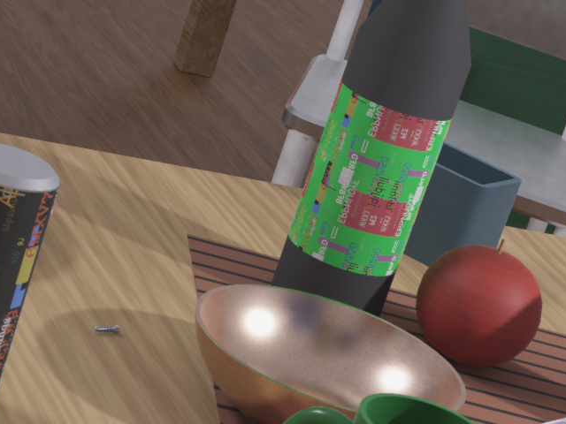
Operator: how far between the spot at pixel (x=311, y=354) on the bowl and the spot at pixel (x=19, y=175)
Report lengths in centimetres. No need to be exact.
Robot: Close to 29 centimetres.
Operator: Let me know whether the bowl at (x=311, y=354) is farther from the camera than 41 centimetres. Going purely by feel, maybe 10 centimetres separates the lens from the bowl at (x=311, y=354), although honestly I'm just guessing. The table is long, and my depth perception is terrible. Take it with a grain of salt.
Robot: yes
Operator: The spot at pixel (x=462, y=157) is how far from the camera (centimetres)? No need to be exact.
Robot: Roughly 148 centimetres.
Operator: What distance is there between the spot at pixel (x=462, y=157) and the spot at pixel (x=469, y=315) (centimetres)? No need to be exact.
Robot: approx 29 centimetres
